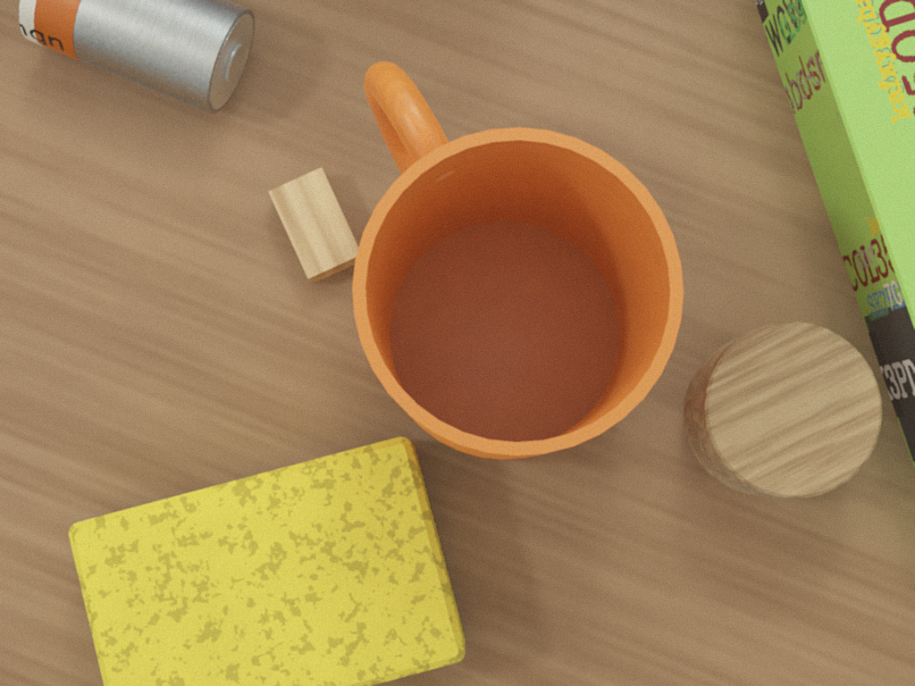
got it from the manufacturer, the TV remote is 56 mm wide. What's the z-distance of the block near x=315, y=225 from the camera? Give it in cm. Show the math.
Physical size ≈ 1.7 cm
Endpoints: (289, 237), (342, 213)
Size in the image = √((342 − 289)² + (237 − 213)²) = 58 px
Focal length ≈ 1340 px
Distance from the camera = focal length × physical size ÷ size in the image = 1340 × 1.7 ÷ 58 = 39.3 cm
